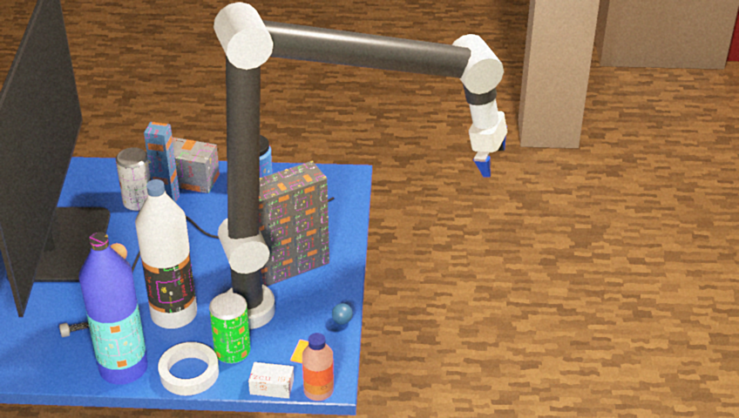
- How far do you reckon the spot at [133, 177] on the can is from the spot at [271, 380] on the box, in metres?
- 0.59 m
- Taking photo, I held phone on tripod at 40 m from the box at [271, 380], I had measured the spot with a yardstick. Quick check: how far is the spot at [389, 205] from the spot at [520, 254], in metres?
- 0.43 m
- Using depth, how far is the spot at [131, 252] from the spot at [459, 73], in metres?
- 0.78 m
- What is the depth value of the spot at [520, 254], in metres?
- 3.41 m
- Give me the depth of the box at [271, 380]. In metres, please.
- I think there's been a mix-up: it looks like 2.1 m, not 40 m.
